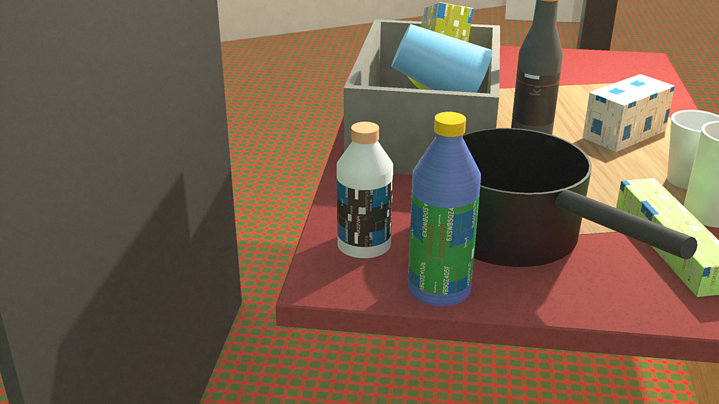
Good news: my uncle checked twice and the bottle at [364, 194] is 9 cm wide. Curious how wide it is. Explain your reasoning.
Physical size = 9.0 cm, as given
There's nothing to calculate: the width is 9.0 cm.
